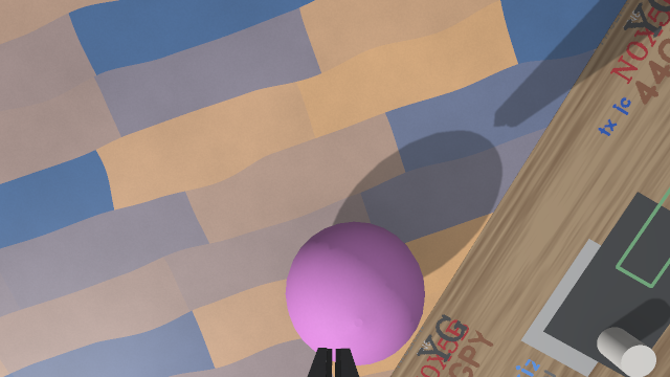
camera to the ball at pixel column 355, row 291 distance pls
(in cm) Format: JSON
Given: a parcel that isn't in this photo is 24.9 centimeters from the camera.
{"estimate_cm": 13.7}
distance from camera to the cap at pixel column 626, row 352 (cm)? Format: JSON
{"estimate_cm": 18}
